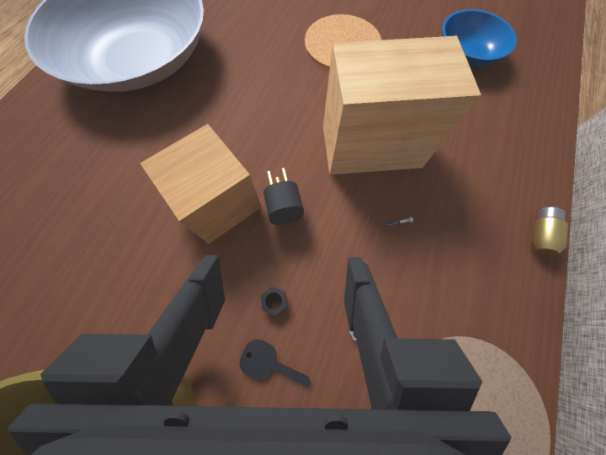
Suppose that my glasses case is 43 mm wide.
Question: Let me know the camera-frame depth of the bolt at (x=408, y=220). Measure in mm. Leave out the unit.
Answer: 226

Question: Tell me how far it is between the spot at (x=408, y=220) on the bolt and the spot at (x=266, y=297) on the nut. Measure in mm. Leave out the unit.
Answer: 140

